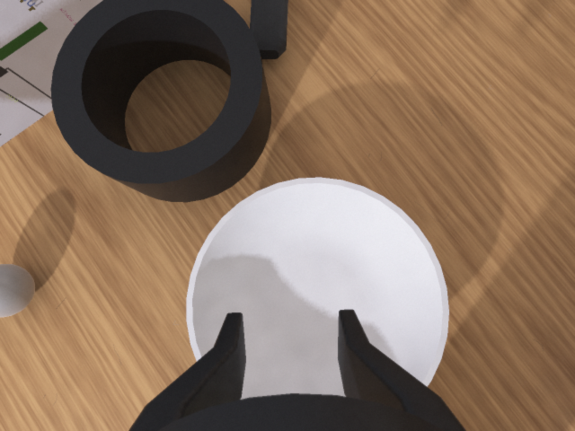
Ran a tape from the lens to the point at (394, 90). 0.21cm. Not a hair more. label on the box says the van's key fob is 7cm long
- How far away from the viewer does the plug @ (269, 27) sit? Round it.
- Approximately 23cm.
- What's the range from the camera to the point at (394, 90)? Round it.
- That 0.21cm doesn't fit this picture. I'd estimate 24cm.
